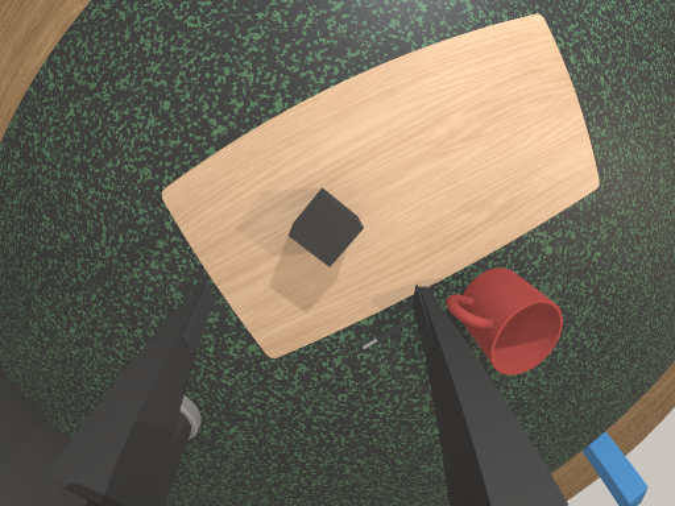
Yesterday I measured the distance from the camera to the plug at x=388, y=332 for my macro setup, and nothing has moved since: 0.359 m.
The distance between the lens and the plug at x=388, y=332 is 0.359 m.
